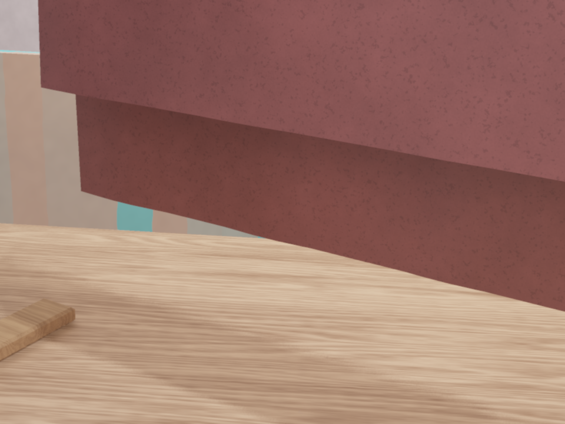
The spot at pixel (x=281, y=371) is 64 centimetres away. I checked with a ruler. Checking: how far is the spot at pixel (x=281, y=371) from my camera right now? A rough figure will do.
64 centimetres
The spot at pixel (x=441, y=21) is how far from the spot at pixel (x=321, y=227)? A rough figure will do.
14 centimetres
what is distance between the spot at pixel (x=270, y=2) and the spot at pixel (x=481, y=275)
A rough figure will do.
18 centimetres
